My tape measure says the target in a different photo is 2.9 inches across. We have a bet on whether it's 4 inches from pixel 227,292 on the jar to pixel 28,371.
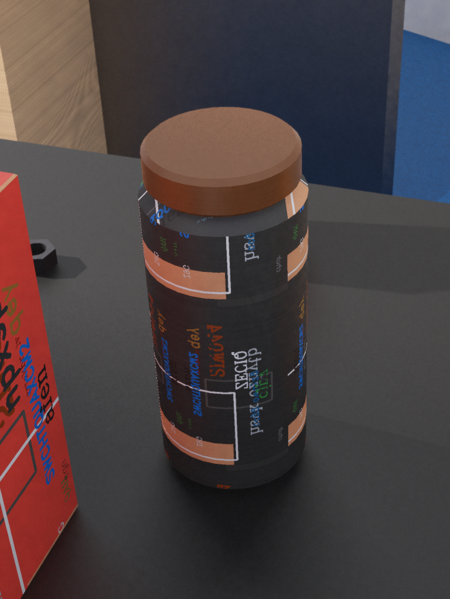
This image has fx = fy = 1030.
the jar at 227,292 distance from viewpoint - 14.3 inches.
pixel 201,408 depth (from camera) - 15.7 inches.
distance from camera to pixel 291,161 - 13.8 inches.
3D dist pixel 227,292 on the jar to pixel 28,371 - 3 inches.
